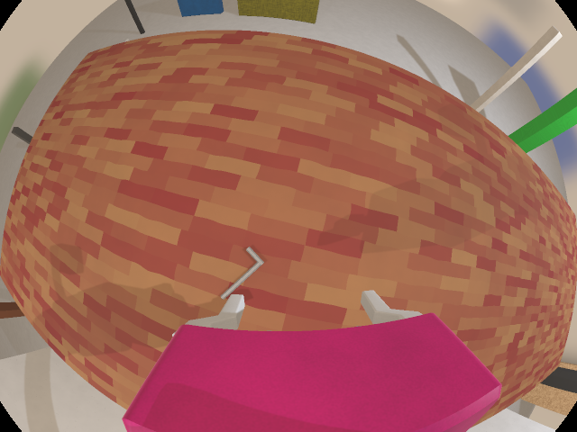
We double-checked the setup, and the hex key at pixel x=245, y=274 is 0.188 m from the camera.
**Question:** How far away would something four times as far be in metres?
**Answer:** 0.752 m

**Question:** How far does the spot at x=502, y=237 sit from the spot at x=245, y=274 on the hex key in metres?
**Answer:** ~0.386 m

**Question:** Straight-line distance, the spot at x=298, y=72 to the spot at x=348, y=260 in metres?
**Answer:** ~0.249 m

